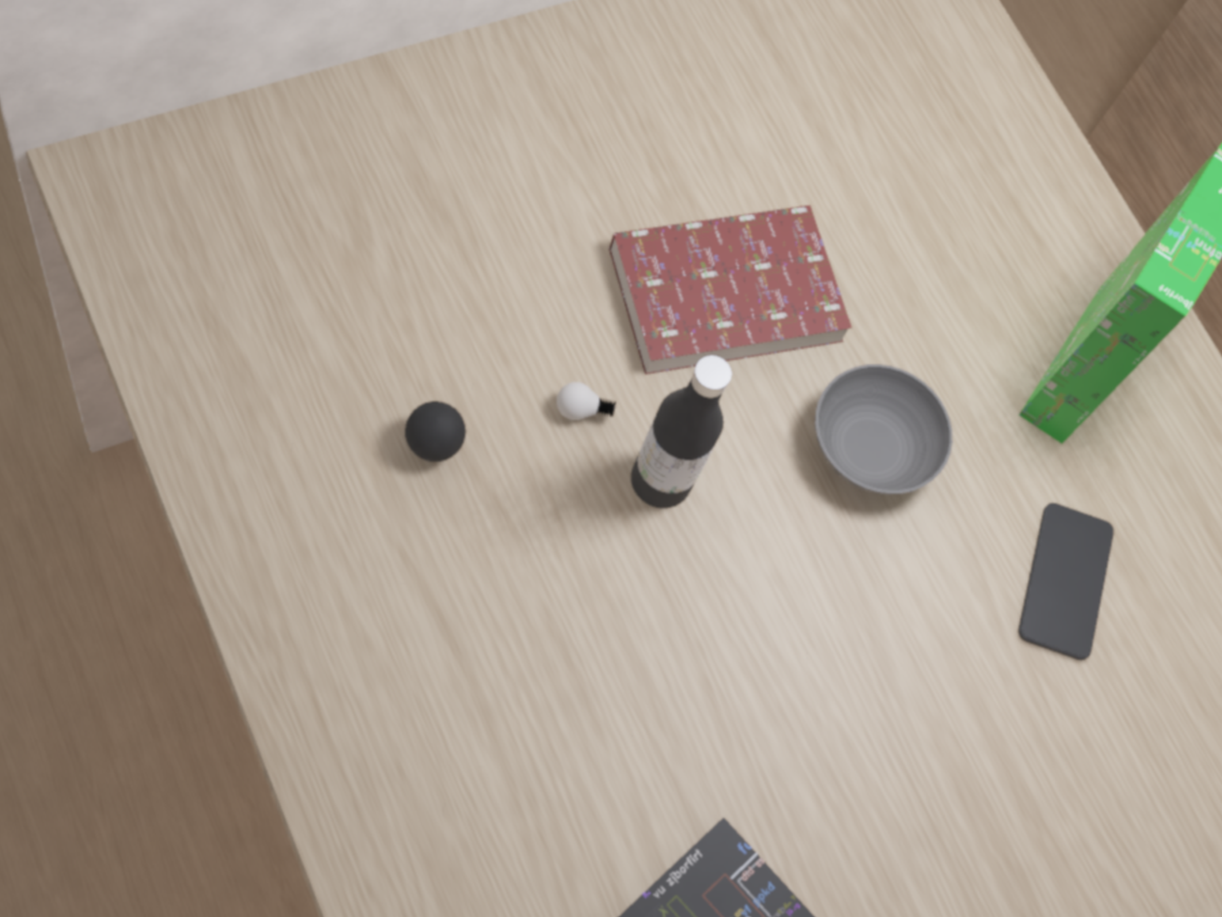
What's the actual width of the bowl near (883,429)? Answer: In reality, the bowl near (883,429) is 0.13 m wide.
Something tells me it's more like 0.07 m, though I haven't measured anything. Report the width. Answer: In reality, the bowl near (883,429) is 0.13 m wide.
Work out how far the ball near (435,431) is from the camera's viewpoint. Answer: Seen from the camera, the ball near (435,431) lies at a depth of 1.6 m.
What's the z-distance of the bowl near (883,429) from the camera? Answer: The bowl near (883,429) has a depth from the camera of 1.73 m.
